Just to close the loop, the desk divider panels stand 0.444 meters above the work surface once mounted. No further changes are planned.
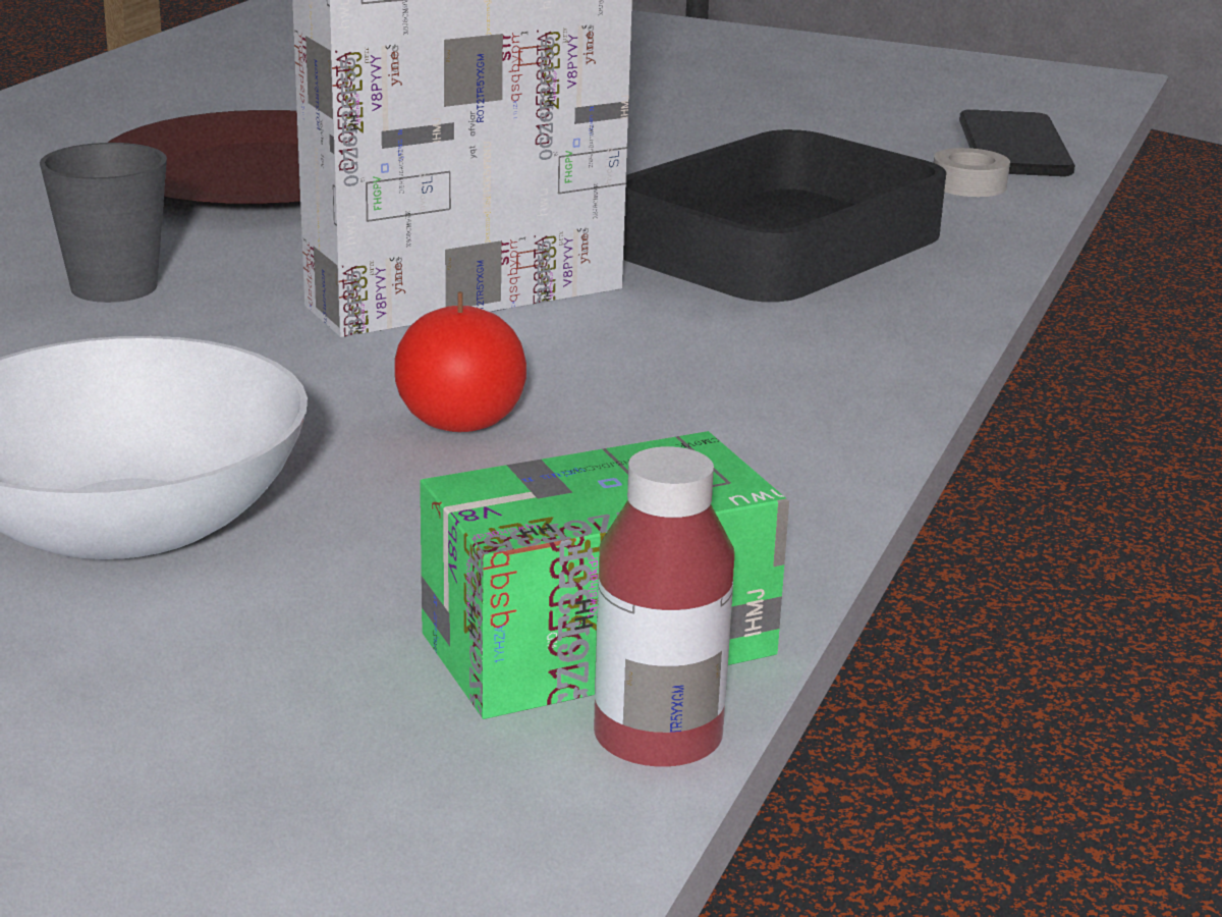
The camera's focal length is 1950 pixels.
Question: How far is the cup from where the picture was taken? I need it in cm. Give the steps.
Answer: Physical size ≈ 9.6 cm
Opposite edges: (103, 143), (103, 302)
Apparent size = 302 - 143 = 159 px
Depth = focal length * physical size / apparent size = 1950 * 9.6 / 159 = 117.7 cm
